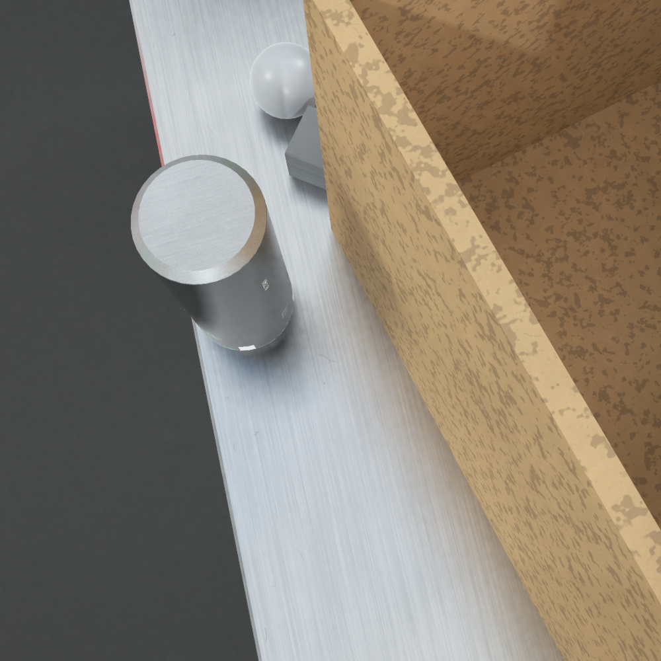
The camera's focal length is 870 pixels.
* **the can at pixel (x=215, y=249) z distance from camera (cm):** 32.8
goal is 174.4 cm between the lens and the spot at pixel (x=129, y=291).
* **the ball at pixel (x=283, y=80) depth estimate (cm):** 44.9
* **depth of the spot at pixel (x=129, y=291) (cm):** 123.8
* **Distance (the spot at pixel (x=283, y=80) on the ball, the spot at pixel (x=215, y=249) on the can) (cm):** 15.7
